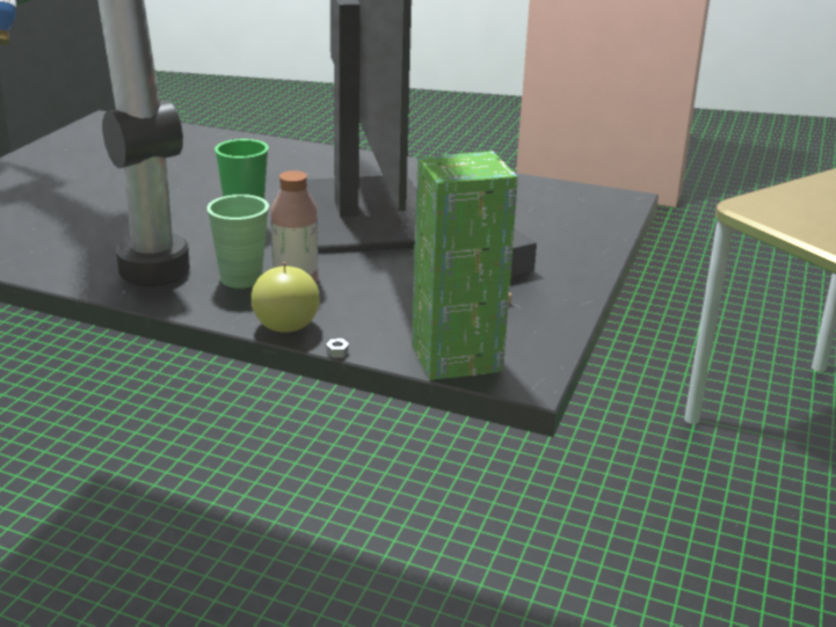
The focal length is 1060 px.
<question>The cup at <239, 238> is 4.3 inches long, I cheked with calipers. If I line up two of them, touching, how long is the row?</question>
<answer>8.6 inches.</answer>
